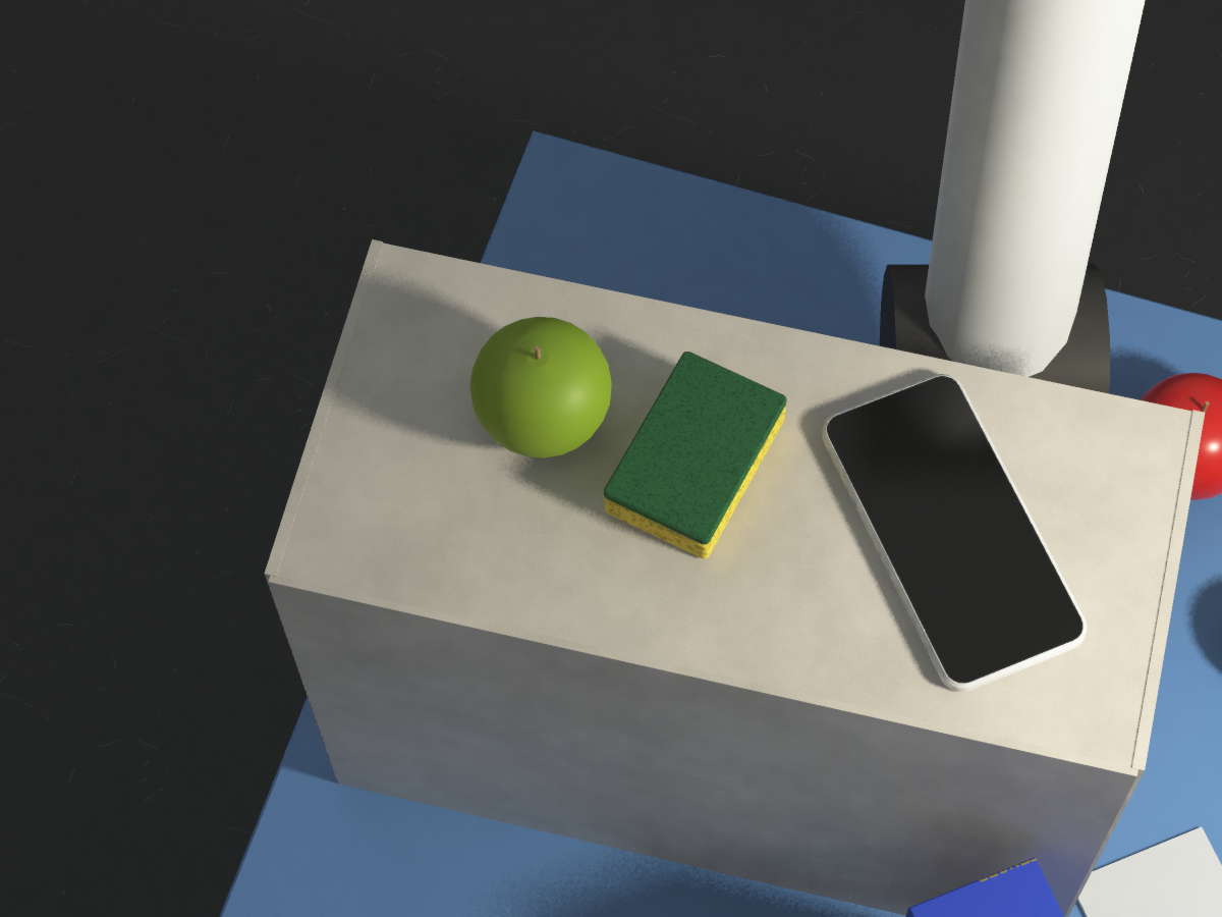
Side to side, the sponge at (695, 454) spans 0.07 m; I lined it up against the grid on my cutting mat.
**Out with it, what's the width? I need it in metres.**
0.07 m

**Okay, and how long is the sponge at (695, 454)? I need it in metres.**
about 0.11 m

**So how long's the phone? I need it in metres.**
about 0.18 m

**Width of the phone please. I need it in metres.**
about 0.09 m

